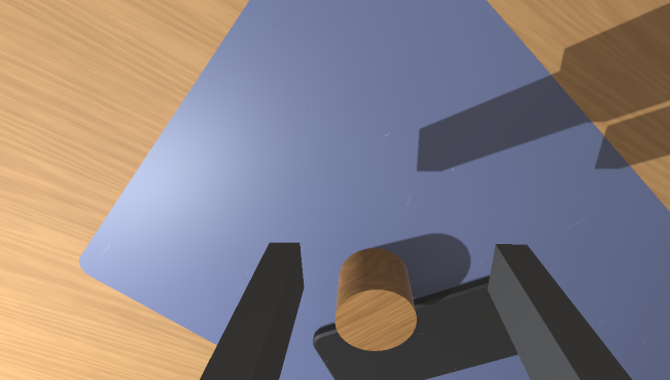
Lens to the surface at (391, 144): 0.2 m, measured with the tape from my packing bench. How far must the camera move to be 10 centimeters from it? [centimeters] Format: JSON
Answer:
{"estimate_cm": 10}
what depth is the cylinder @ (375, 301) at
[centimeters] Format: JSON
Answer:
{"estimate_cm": 20}
